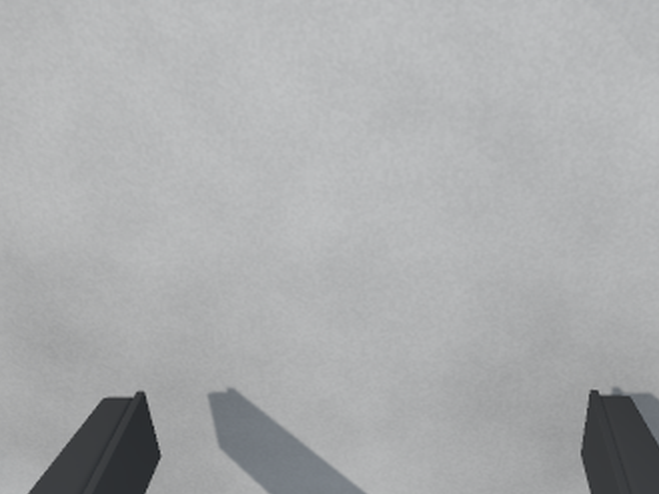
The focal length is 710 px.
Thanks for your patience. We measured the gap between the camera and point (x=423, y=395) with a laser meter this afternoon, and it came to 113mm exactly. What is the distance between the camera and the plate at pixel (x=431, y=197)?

95mm

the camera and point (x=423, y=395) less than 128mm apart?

yes

